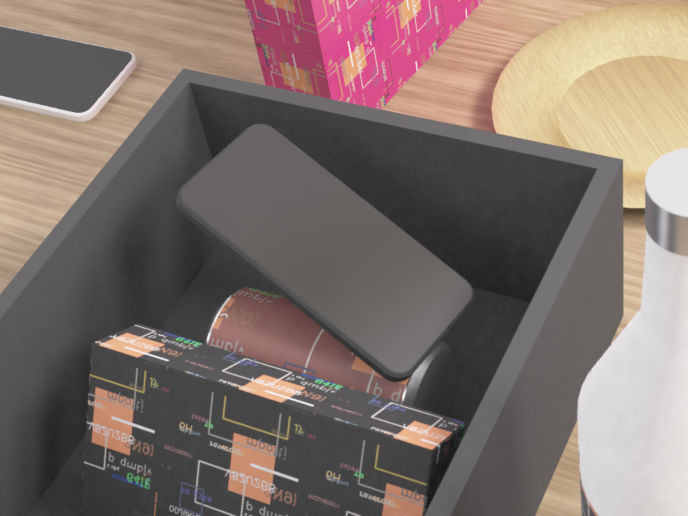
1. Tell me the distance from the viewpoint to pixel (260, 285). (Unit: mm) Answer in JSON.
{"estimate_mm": 811}
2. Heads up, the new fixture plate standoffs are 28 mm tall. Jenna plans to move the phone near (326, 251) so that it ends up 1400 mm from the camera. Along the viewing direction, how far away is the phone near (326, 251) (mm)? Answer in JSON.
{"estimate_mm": 678}
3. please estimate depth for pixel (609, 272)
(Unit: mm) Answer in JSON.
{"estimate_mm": 700}
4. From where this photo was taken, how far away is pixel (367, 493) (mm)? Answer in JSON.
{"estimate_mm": 609}
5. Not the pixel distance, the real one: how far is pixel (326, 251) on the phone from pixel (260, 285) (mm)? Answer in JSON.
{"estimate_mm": 140}
